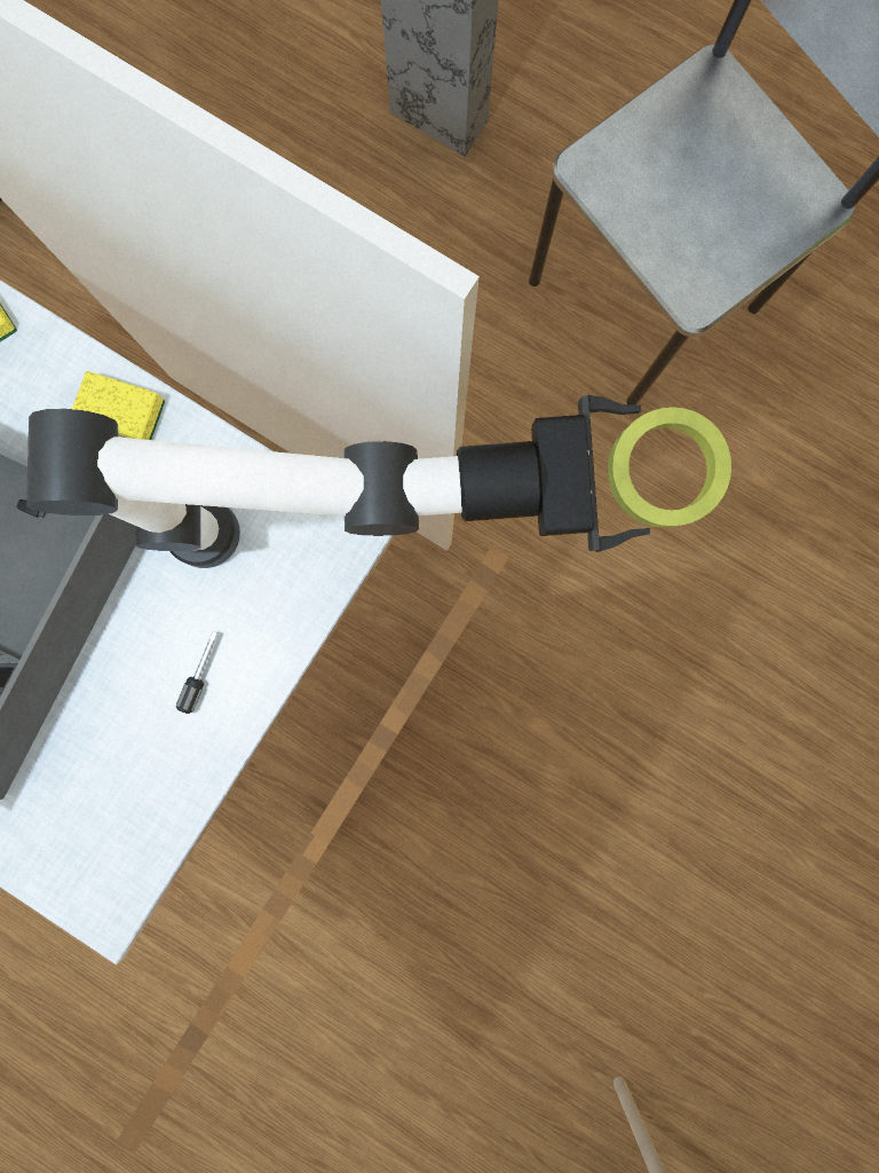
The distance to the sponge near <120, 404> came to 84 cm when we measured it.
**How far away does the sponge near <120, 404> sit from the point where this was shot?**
84 cm.

